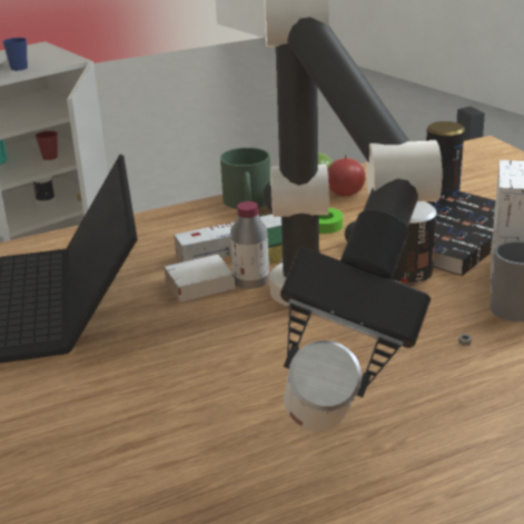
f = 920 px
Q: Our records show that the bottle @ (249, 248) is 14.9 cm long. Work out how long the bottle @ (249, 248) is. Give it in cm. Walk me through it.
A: Real size = 14.9 cm (from the question)
So the length is 14.9 cm.
